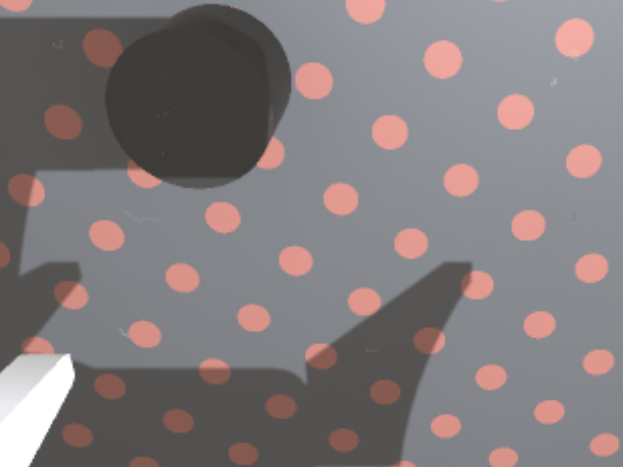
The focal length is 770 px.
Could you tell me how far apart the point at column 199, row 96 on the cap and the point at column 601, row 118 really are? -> approx. 10.1 cm
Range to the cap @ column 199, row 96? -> approx. 17.1 cm
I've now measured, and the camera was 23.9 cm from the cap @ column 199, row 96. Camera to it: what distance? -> 23.9 cm
